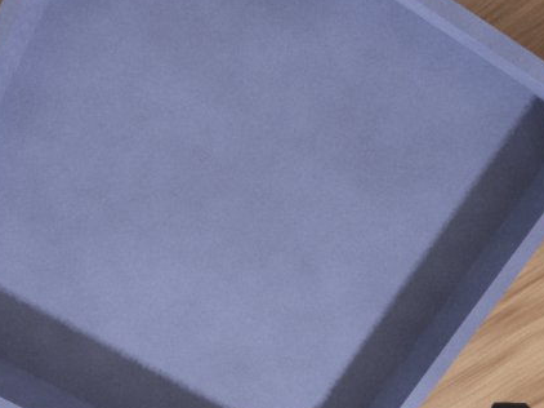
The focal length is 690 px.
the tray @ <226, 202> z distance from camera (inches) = 9.4
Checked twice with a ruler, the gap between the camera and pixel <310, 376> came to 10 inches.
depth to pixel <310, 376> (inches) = 10
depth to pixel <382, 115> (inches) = 9.2
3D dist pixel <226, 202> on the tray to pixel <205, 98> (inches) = 1.4
